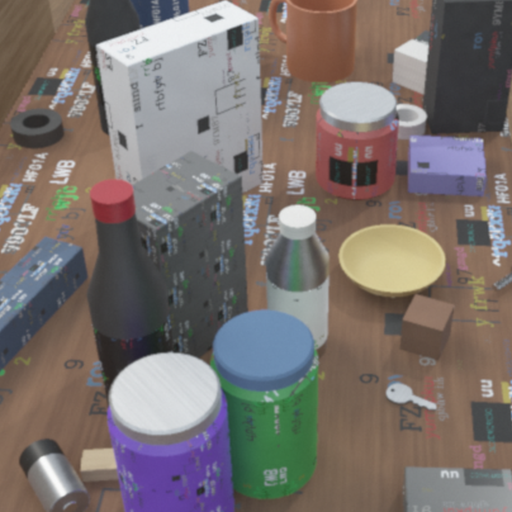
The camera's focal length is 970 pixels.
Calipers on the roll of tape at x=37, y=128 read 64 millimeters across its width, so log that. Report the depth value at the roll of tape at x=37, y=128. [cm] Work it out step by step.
True size = 6.4 cm (from the question)
Edge pixels: (12, 128), (62, 128)
Apparent size = 62 − 12 = 50 px
Distance from the camera = focal length × true size / apparent size = 970 × 6.4 / 50 = 124.2 cm
